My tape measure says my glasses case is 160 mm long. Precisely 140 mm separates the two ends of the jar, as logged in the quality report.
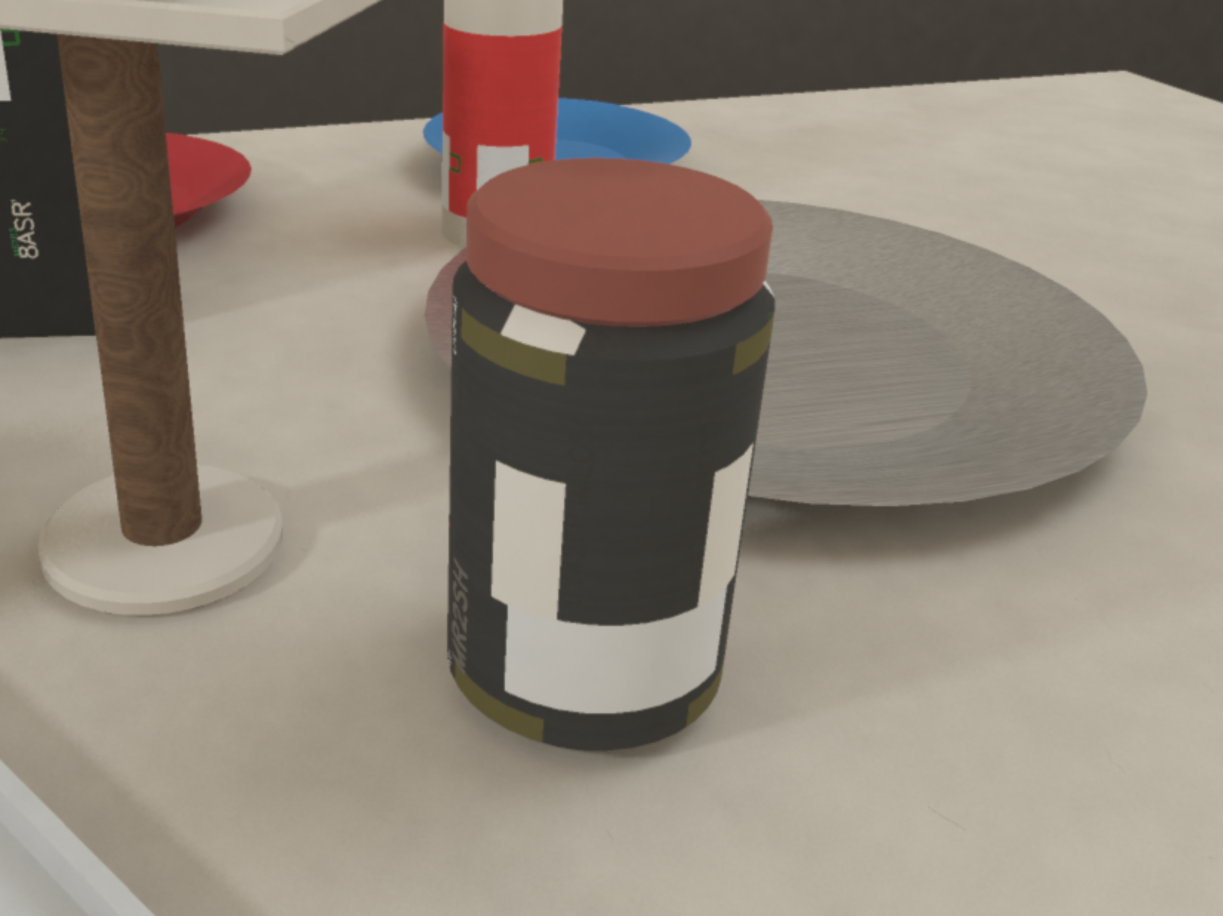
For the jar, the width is 68 mm.
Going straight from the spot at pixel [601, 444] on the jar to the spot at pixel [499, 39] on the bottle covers 329 mm.
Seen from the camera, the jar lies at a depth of 261 mm.
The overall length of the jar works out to 140 mm.
